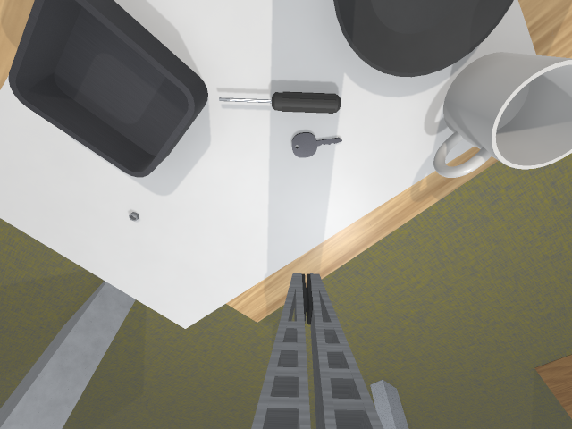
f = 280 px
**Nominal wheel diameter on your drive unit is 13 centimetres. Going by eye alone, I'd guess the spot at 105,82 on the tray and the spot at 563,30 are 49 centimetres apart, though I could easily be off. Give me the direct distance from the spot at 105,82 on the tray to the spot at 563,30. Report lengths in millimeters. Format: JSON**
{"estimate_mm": 406}

